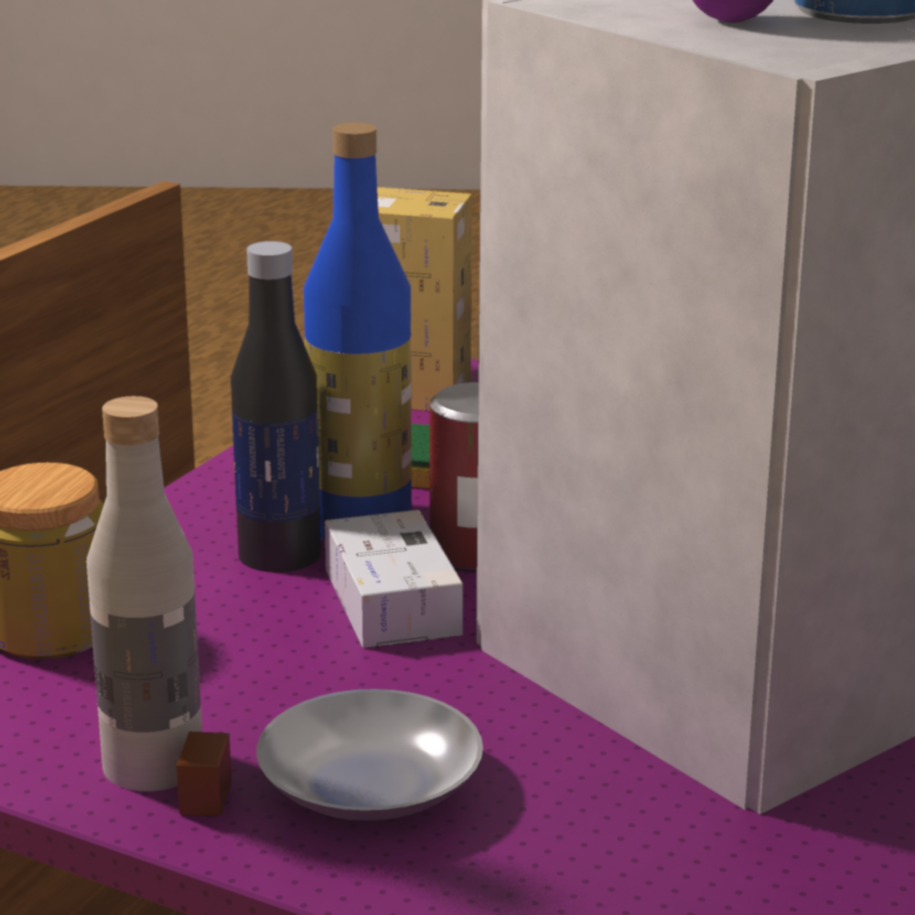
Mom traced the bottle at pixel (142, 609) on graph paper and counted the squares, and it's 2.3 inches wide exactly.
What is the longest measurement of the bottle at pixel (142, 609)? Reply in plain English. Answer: It's 9.2 inches long.
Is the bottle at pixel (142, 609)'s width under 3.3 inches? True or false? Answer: True
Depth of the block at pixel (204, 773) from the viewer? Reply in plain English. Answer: That's 45.4 inches.
